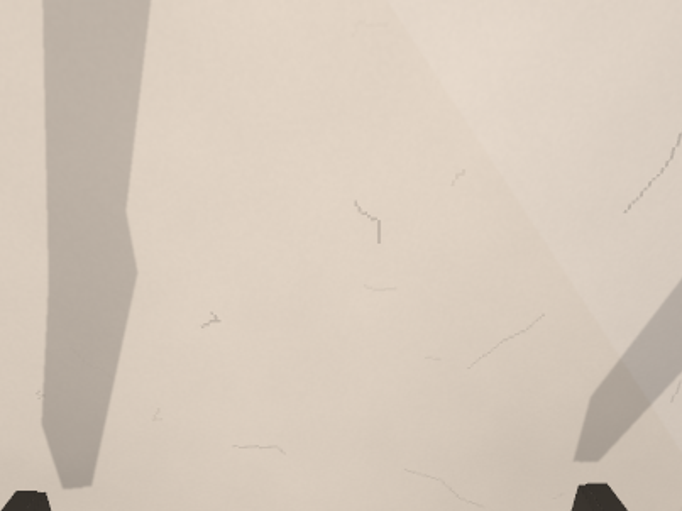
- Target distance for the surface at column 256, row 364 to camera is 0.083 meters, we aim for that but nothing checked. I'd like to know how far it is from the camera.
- 0.093 meters
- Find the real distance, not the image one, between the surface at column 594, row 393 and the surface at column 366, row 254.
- 0.053 meters
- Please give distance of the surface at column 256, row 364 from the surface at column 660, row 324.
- 0.072 meters
